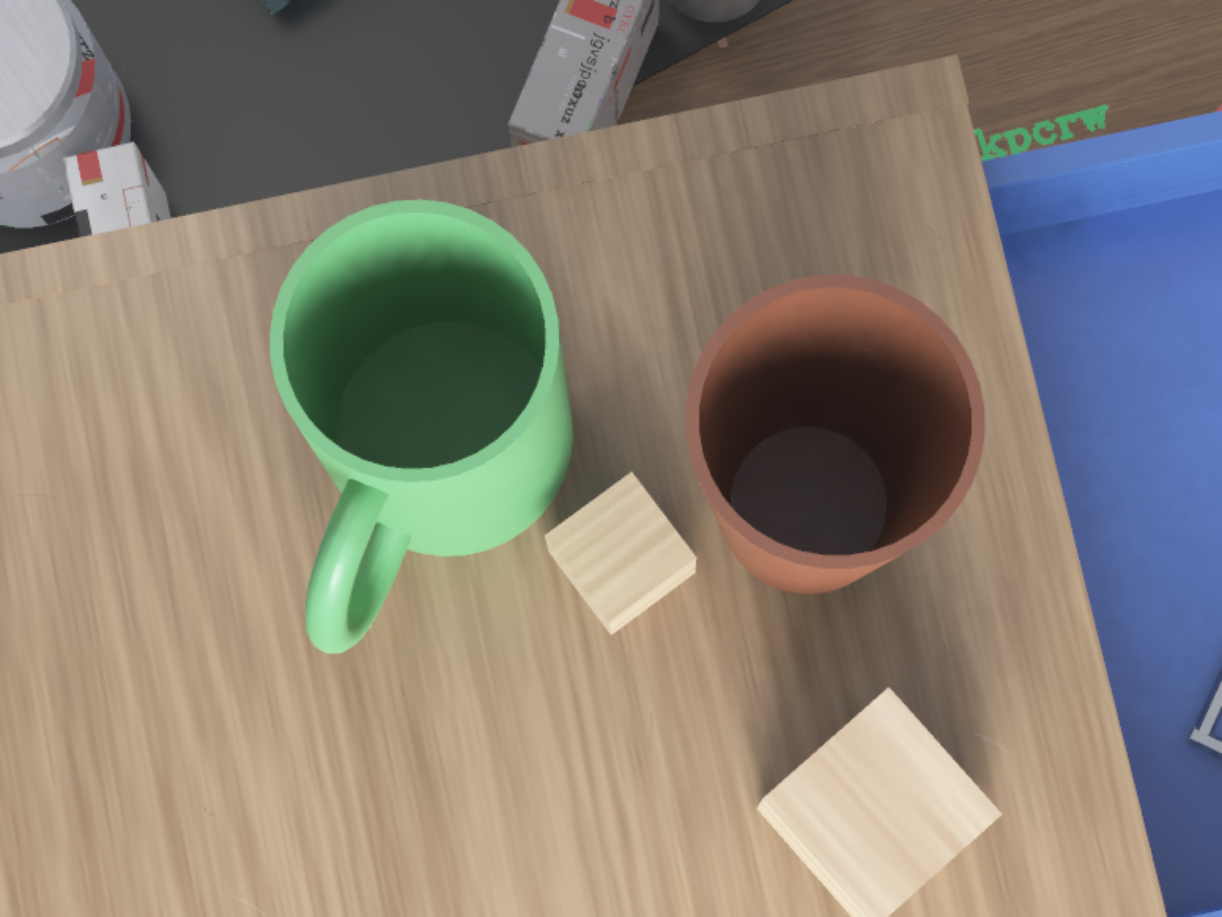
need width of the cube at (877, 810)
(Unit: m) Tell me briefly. For the cube at (877, 810), the width is 0.044 m.
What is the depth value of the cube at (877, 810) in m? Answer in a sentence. The z-distance from the camera to the cube at (877, 810) is 0.676 m.
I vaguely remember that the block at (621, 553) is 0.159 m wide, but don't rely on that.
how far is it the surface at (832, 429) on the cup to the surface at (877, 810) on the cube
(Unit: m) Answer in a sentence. The segment joining the surface at (832, 429) on the cup and the surface at (877, 810) on the cube has a length of 0.108 m.
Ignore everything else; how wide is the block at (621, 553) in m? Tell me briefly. The block at (621, 553) has a width of 0.029 m.
